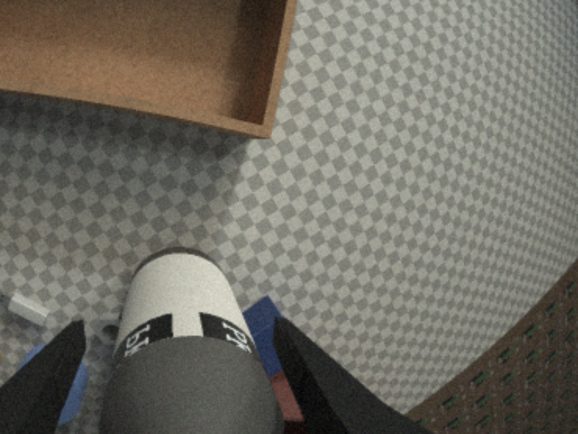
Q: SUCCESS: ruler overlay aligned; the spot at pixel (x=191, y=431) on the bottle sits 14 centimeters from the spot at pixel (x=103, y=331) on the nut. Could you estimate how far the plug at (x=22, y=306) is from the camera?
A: The camera is separated from the plug at (x=22, y=306) by 17.3 centimeters.
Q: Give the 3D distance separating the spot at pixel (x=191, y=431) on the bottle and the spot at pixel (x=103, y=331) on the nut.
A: A straight line from the spot at pixel (x=191, y=431) on the bottle to the spot at pixel (x=103, y=331) on the nut would be 14 centimeters long.
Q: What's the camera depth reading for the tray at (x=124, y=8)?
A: The camera is separated from the tray at (x=124, y=8) by 16.7 centimeters.
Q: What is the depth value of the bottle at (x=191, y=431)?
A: Along the camera's viewing axis, the bottle at (x=191, y=431) is 8 centimeters out.
